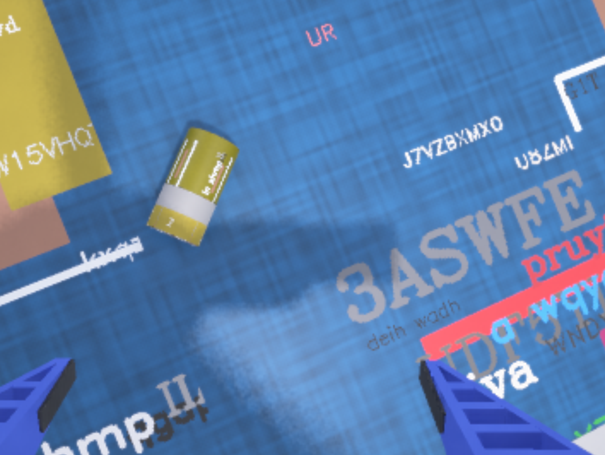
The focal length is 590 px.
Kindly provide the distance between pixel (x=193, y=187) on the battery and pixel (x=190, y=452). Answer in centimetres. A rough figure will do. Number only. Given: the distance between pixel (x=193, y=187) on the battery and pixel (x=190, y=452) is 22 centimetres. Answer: 22
